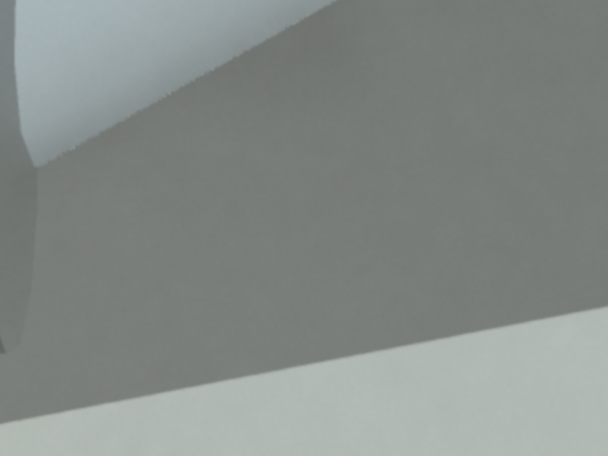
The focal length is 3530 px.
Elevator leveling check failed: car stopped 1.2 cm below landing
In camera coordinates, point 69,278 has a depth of 213 cm.
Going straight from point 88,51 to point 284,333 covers 157 cm.
